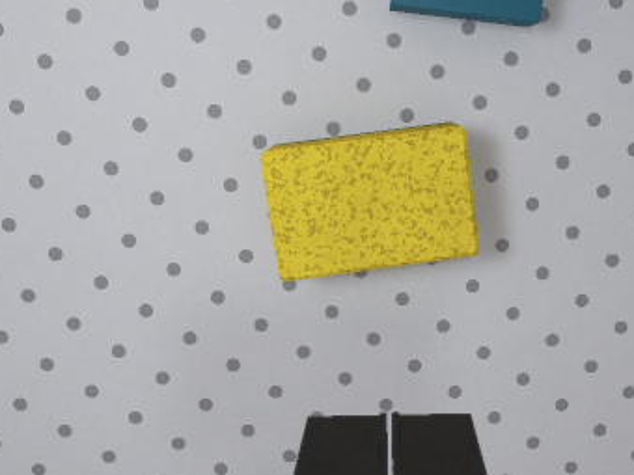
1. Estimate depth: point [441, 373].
39.7 centimeters
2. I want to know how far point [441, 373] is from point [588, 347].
7.9 centimeters
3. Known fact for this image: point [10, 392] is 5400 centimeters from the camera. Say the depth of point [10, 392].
About 41.2 centimeters, going by the photo. Is 5400 centimeters a typo?
